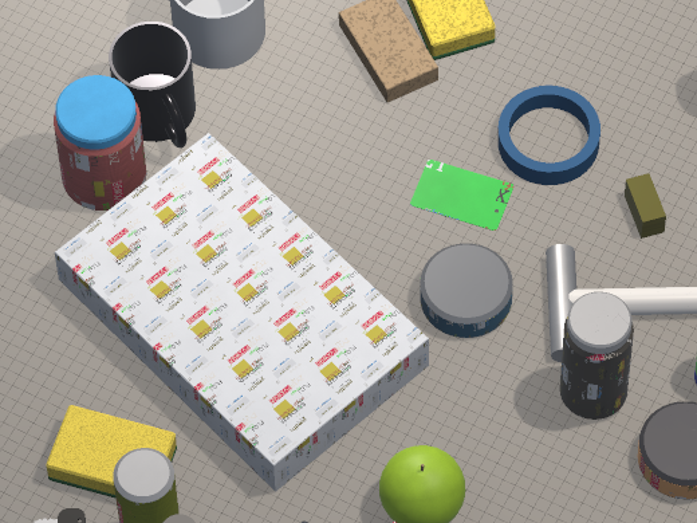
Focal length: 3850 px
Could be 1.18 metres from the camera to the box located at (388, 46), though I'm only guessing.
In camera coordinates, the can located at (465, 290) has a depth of 3.52 metres.
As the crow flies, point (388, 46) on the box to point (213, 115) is 0.18 metres.
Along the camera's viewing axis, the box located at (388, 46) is 3.67 metres out.
